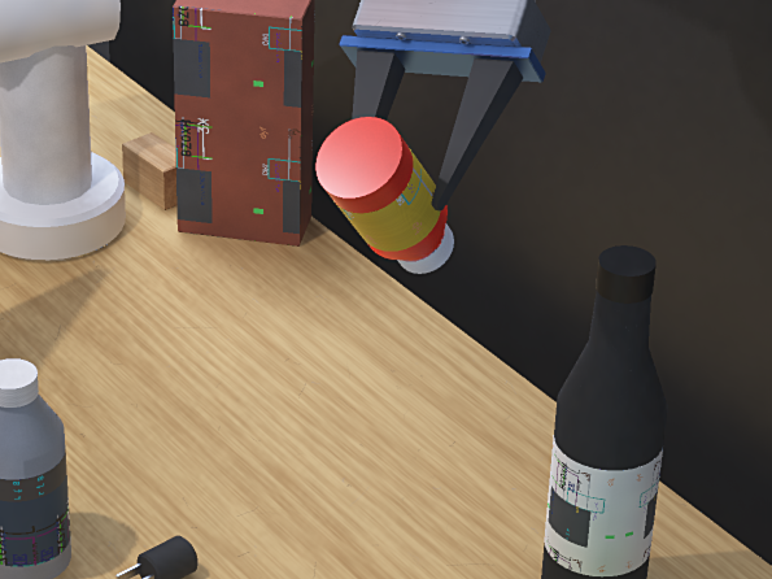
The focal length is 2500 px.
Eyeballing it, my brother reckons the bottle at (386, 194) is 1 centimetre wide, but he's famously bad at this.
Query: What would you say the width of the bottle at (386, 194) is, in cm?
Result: 4.2
